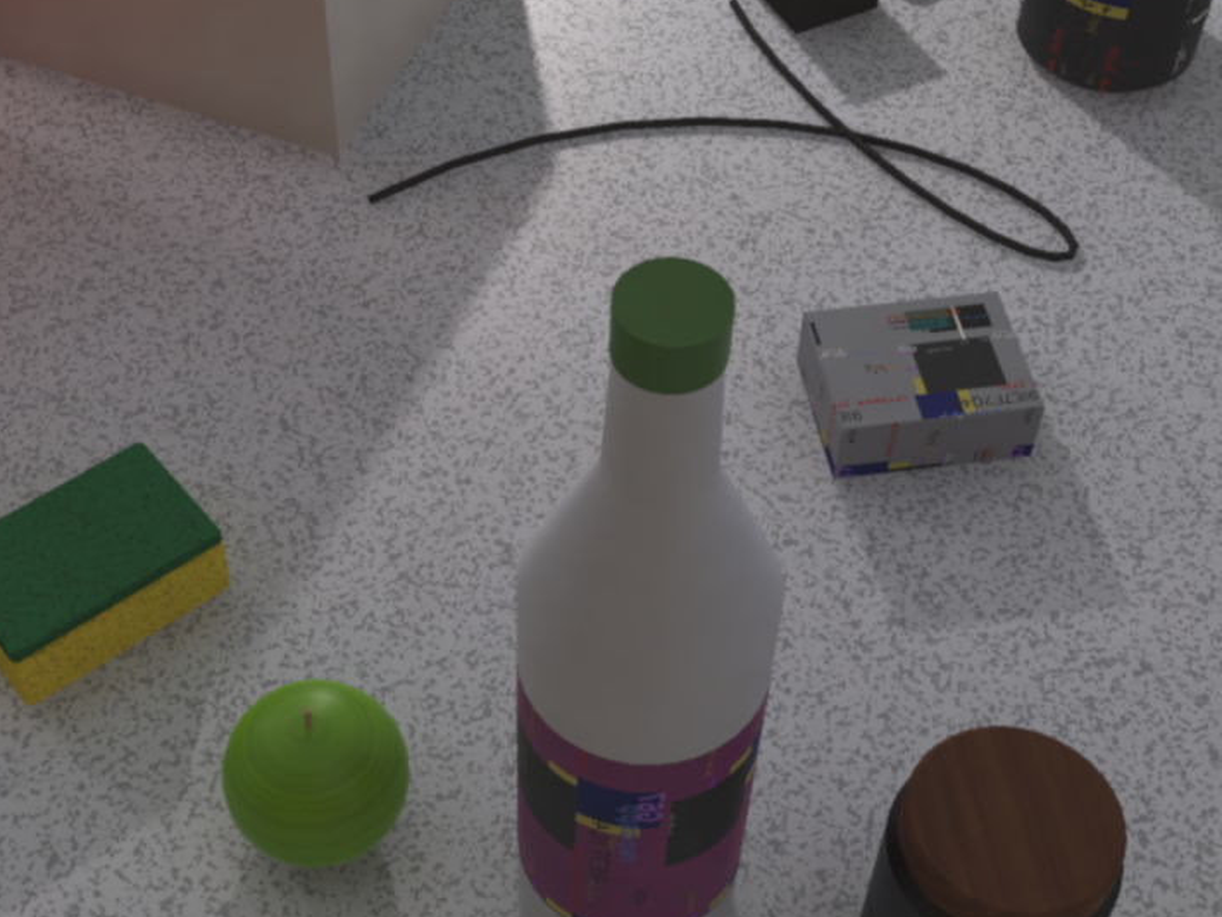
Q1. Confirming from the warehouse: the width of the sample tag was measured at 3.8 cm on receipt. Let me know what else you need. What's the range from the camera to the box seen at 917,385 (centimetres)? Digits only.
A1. 83.1

